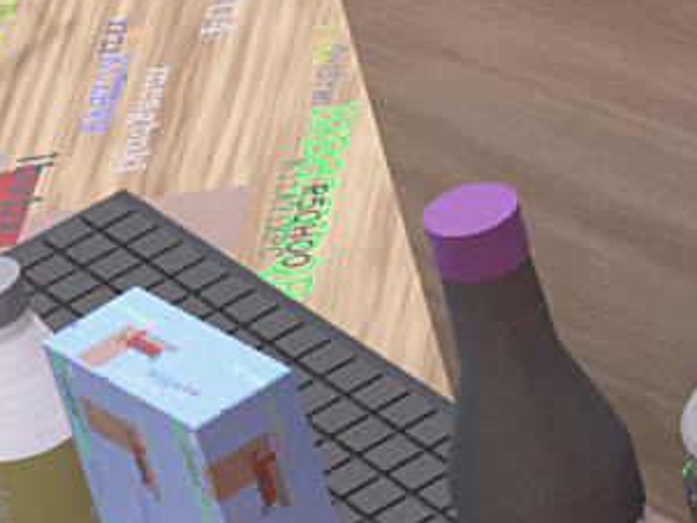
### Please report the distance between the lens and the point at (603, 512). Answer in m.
Estimated at 1.64m.

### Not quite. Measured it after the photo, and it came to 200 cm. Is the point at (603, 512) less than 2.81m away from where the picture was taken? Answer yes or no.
Yes.

